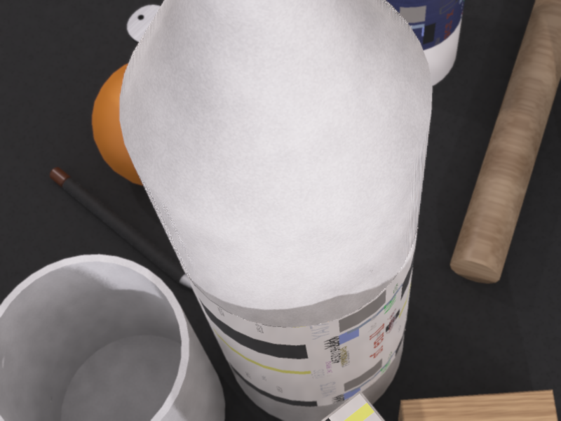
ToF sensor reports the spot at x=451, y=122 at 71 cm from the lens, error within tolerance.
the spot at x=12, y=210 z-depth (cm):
70.9
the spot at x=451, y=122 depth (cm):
71
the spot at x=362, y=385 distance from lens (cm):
56.6
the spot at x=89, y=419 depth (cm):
63.4
